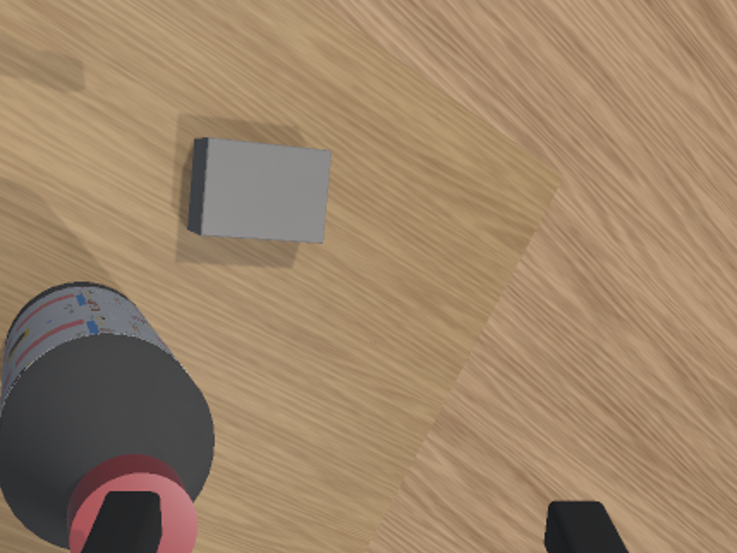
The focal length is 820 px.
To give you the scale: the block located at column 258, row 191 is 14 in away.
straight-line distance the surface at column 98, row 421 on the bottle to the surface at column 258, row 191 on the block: 6 in
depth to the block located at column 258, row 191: 14 in
